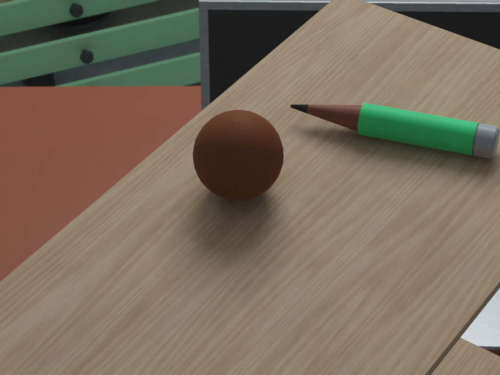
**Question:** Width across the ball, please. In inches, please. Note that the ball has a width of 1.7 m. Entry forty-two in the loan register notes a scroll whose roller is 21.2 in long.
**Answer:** That 1.7 m doesn't fit this picture. I'd estimate 1.7 in.

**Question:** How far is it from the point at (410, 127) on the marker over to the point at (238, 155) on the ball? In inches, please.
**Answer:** 3.8 in

